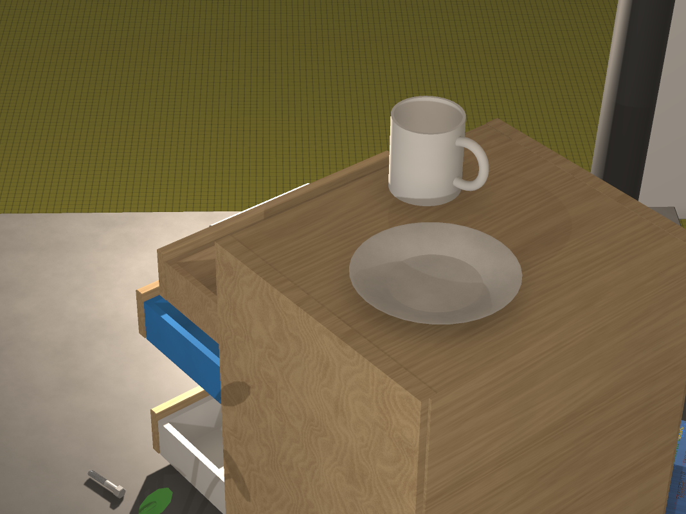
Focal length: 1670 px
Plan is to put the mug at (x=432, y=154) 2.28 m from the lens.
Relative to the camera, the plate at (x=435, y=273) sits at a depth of 1.58 m.
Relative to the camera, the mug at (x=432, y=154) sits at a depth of 1.64 m.
